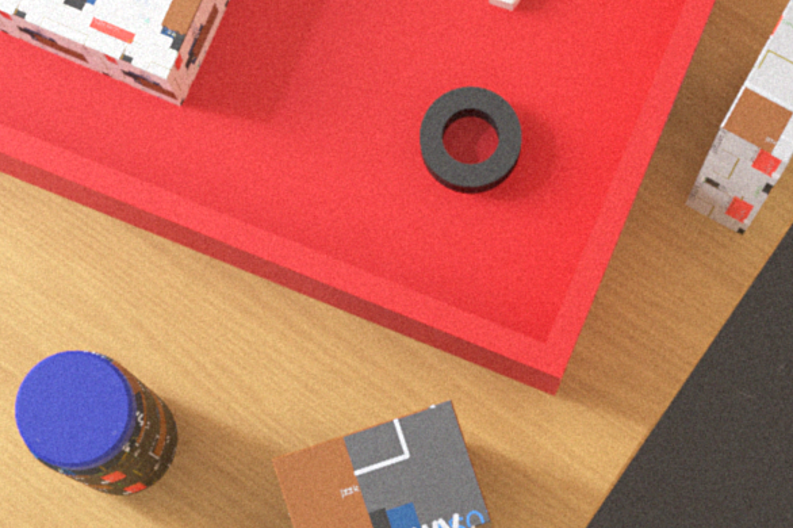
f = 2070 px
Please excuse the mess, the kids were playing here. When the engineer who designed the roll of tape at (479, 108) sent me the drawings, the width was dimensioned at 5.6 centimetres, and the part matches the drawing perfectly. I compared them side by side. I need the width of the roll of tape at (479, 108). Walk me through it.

Actual size ~ 5.6 cm (your figure)
So the width is 5.6 cm.
